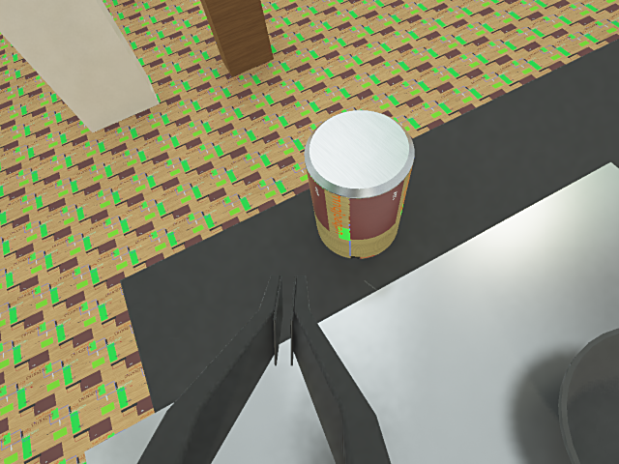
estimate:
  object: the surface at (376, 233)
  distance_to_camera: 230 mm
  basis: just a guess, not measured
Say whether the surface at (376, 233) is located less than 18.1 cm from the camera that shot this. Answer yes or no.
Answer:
No
